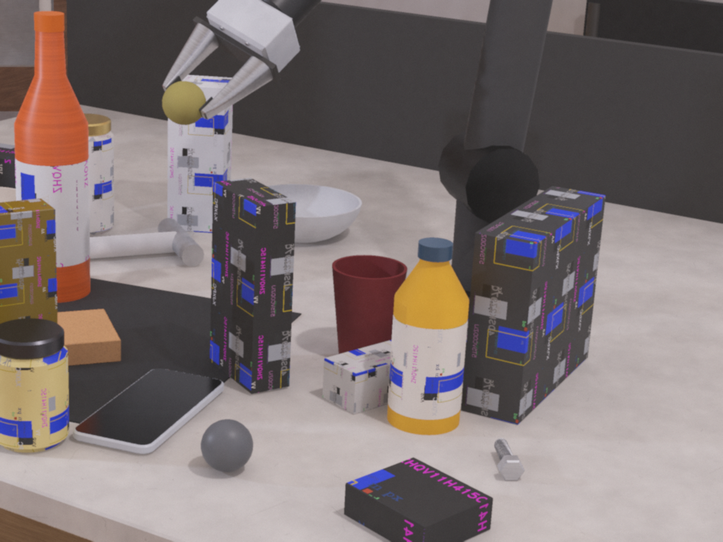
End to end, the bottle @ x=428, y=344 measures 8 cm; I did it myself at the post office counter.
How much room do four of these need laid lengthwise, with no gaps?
32 cm
